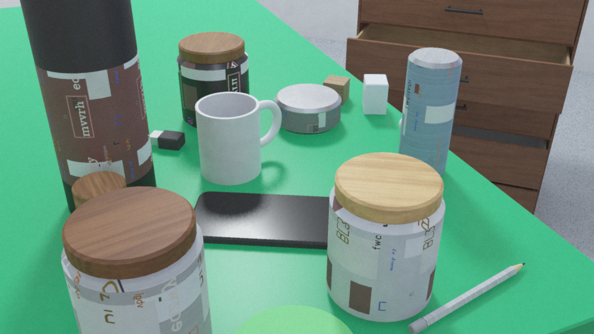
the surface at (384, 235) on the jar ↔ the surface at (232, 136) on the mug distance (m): 0.24
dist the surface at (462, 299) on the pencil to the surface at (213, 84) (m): 0.38
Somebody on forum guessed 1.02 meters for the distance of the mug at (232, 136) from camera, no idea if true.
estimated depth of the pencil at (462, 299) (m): 0.47
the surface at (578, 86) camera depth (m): 3.25
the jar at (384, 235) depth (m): 0.41
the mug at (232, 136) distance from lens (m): 0.6
